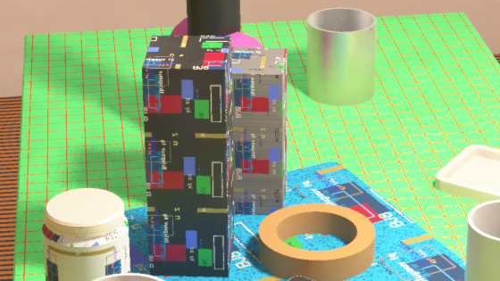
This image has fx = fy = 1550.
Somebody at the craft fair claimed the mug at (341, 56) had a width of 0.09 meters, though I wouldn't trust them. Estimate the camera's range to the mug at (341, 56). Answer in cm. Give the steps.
Physical size ≈ 7.7 cm
Edge pixels: (307, 56), (375, 57)
Size in the image = sqrt((375 - 307)^2 + (57 - 56)^2) = 68 px
Distance from the camera = focal length * physical size / size in the image = 1550 * 7.7 / 68 = 175.5 cm
